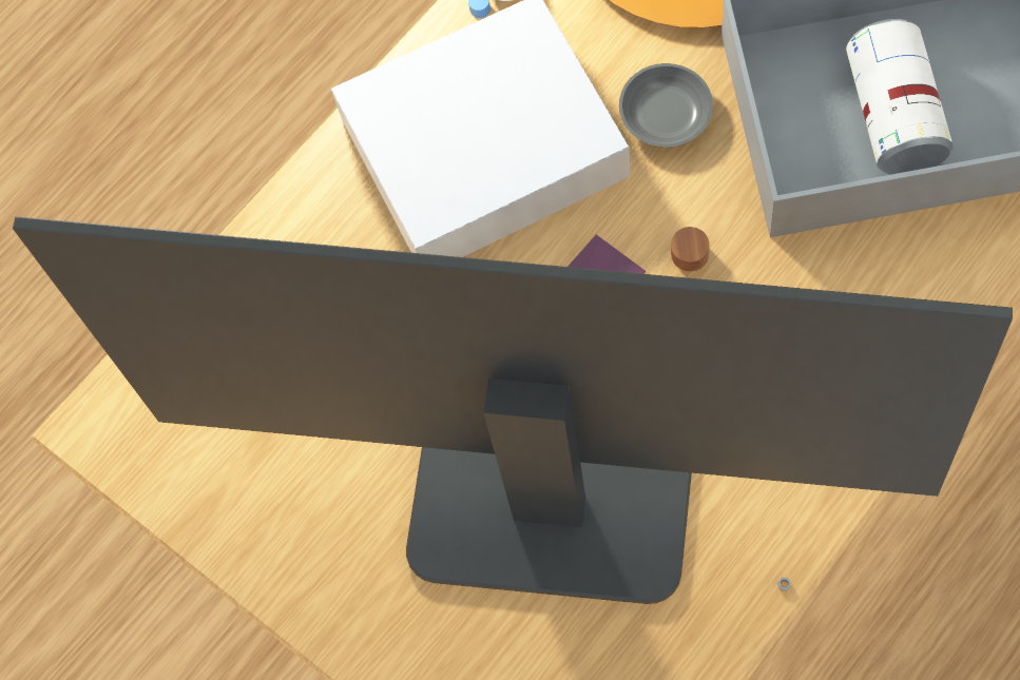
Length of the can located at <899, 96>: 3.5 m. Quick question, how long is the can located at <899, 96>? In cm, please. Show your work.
3.5 m can't be right, so I'll go by the picture.
Depth ≈ 170.5 cm
Opposite edges: (879, 21), (918, 169)
Apparent size = √((918 − 879)² + (169 − 21)²) = 153 px
Focal length ≈ 2000 px
Actual size = depth × apparent size ÷ focal length = 170.5 × 153 ÷ 2000 = 13.0 cm
